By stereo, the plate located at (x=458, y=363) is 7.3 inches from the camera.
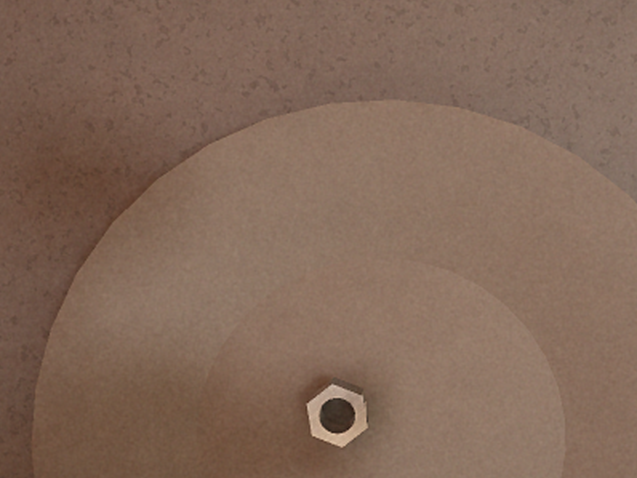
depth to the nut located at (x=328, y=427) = 7.2 inches
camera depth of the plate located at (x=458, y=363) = 7.3 inches
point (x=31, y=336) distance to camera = 8.2 inches
